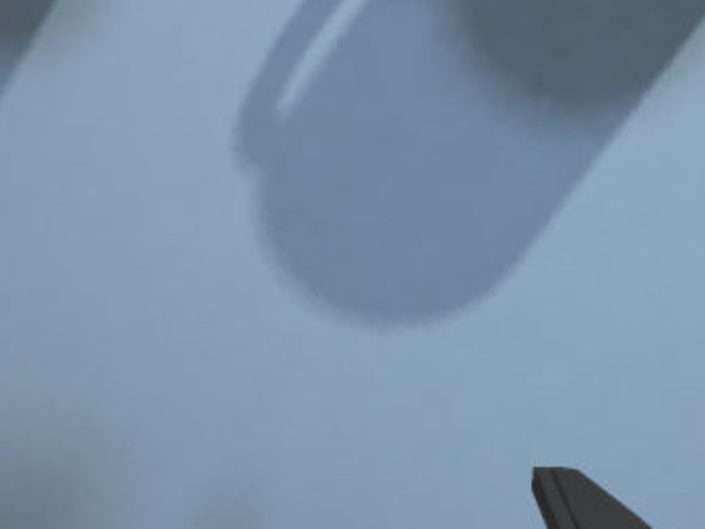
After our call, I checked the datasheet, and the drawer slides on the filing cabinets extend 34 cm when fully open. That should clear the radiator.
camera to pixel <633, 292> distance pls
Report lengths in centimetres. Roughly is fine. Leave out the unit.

29

